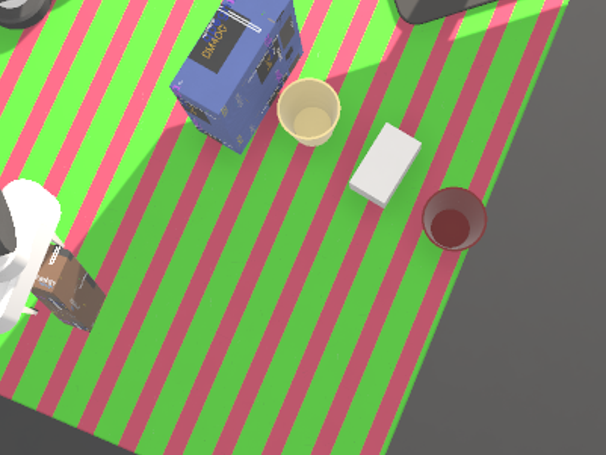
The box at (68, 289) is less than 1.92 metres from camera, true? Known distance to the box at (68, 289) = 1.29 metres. Yes.
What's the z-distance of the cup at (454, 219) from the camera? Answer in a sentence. The camera is separated from the cup at (454, 219) by 1.54 metres.
